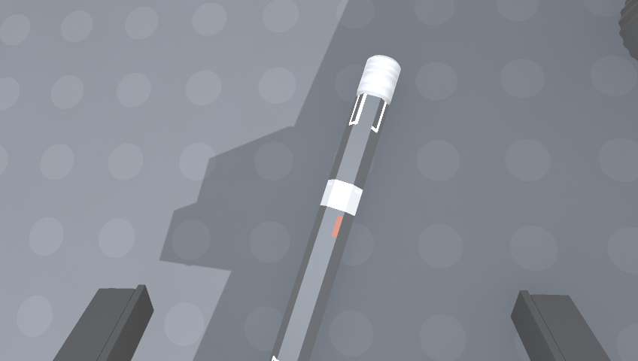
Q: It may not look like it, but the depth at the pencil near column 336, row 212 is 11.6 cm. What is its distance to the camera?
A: 11.6 cm
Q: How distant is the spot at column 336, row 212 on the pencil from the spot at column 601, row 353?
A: 7 cm
